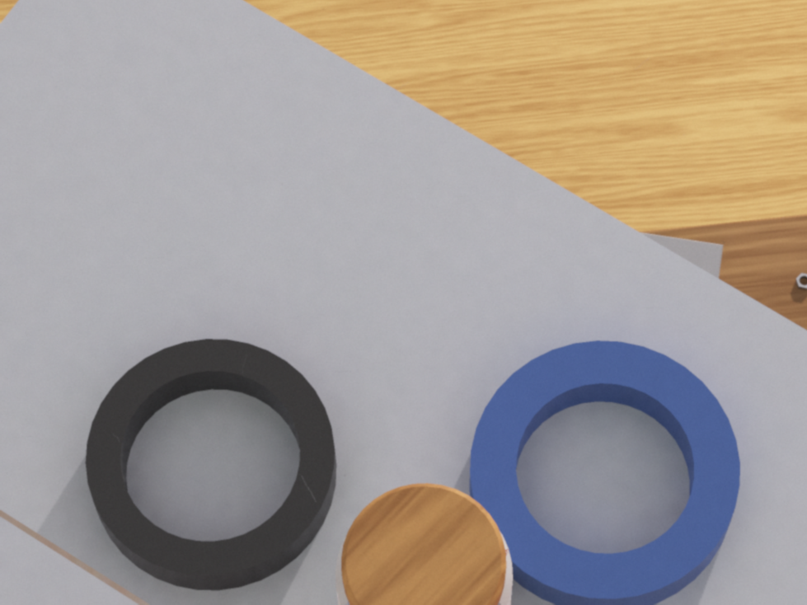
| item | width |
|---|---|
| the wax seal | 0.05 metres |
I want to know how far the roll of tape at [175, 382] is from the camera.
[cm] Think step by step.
Physical size ~ 10.5 cm
Edges: (94, 503), (331, 425)
Apparent size = sqrt((331 - 94)**2 + (503 - 425)**2) = 250 px
Focal length ~ 2840 px
Depth = focal length * physical size / apparent size = 2840 * 10.5 / 250 = 119.3 cm
